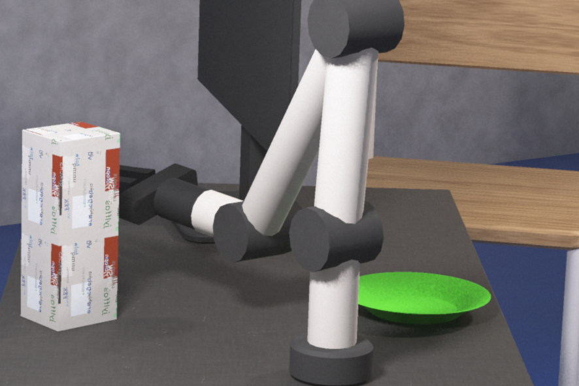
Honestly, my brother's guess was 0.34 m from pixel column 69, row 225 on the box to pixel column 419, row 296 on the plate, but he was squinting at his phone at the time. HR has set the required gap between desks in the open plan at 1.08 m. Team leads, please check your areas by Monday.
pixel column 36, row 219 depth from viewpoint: 2.31 m.
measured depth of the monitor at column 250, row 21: 2.67 m.
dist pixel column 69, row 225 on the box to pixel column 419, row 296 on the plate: 0.41 m.
